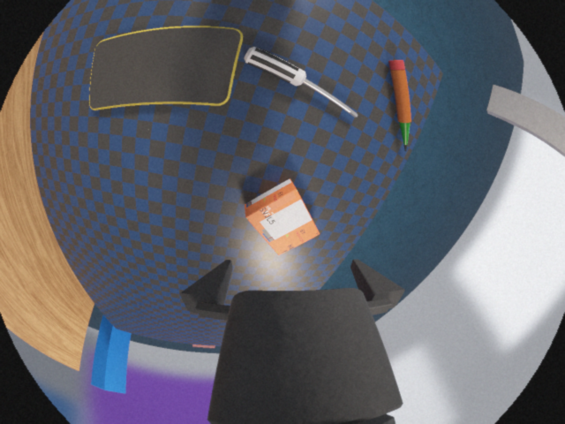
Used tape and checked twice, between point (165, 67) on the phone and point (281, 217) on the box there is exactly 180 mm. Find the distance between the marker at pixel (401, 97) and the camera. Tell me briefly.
145 mm.
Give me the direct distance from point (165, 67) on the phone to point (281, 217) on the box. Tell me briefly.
180 mm
